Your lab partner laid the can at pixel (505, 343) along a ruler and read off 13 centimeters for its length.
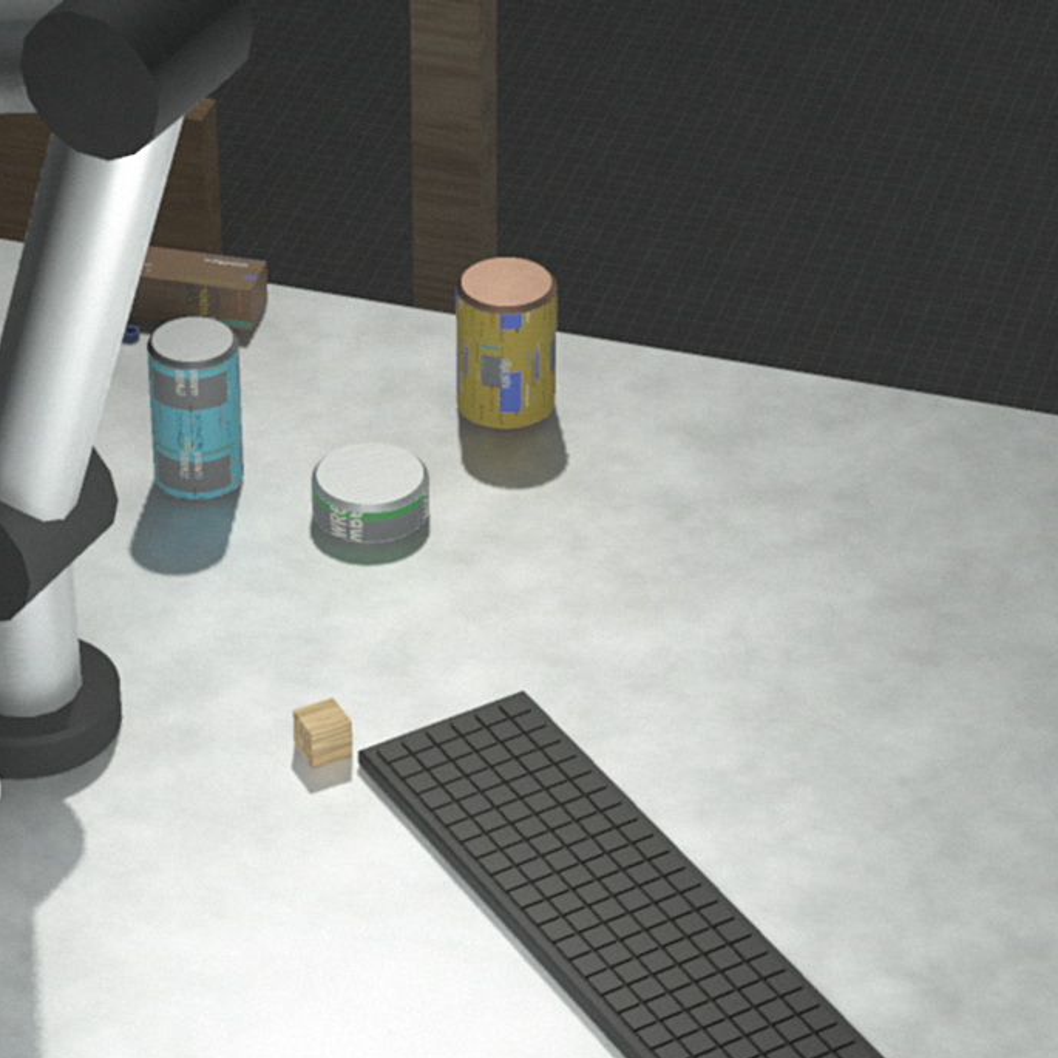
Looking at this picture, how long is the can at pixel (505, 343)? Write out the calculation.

Physical span ≈ 13.0 cm, as given
There's nothing to calculate: the length is 13.0 cm.
